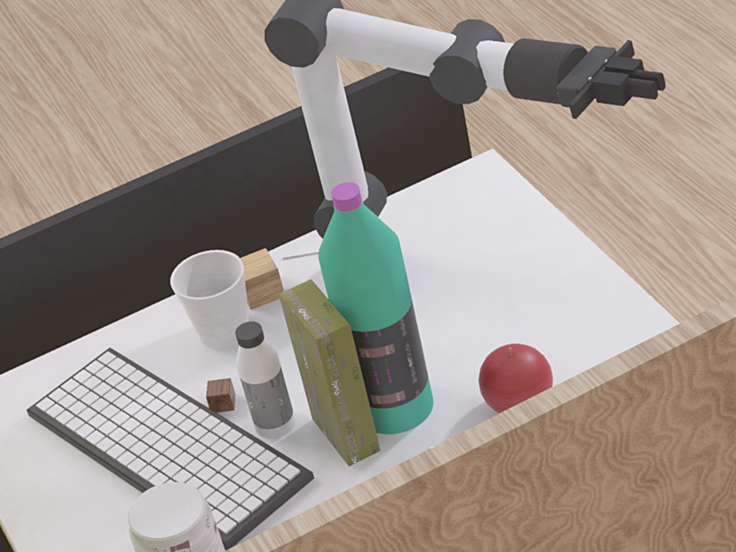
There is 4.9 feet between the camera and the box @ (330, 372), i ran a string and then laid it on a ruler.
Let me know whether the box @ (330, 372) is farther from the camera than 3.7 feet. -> Yes
